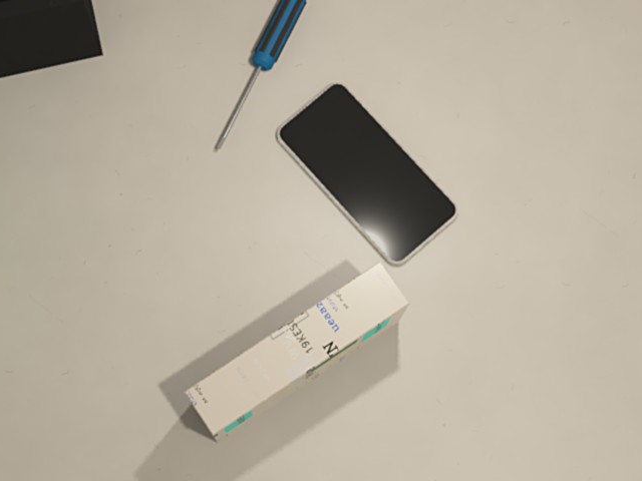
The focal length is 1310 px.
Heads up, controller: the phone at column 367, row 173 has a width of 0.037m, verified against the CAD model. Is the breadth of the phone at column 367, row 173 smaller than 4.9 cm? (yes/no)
Yes
